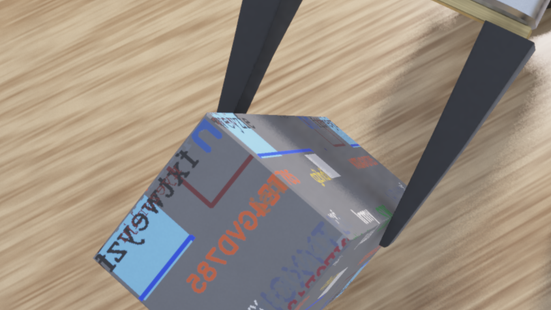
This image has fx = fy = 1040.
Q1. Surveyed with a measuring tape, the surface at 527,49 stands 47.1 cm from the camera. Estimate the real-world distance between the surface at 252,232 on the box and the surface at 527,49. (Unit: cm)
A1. It comes to 15.8 centimetres.

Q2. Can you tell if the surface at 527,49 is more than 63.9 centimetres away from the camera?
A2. No.

